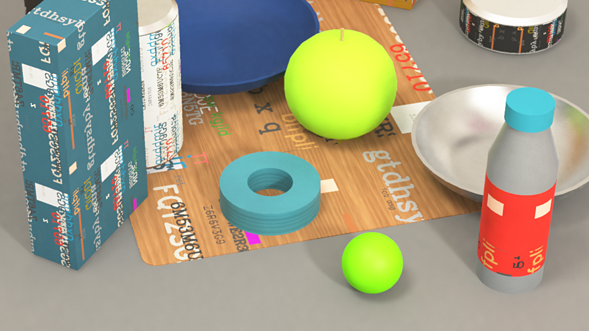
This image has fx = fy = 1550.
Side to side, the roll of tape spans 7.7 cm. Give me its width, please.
7.7 cm.
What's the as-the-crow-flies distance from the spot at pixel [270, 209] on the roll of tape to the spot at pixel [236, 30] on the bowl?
Roughly 27.8 cm.
